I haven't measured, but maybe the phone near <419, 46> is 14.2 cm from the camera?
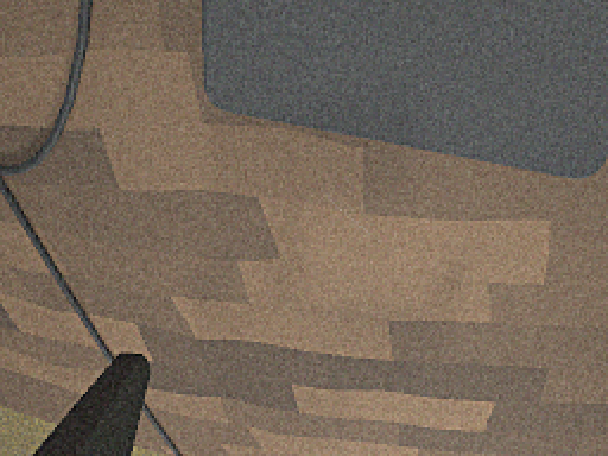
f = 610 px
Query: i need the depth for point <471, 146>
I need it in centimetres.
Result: 19.4 cm
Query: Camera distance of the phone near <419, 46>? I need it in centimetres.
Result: 17.4 cm
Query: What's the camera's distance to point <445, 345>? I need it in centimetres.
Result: 28.3 cm
